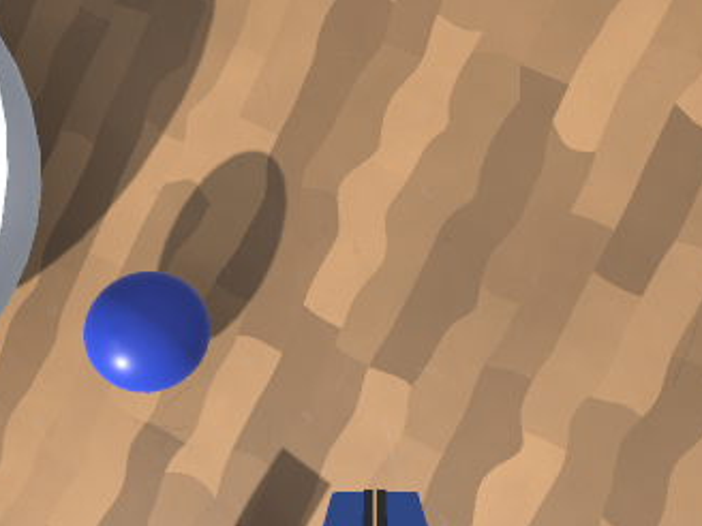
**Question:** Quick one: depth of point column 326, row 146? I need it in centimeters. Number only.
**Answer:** 27.5

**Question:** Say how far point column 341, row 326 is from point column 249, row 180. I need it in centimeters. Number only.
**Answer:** 6.6

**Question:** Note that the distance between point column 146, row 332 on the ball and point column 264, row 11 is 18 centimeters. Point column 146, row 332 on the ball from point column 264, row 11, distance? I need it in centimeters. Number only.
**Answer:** 18

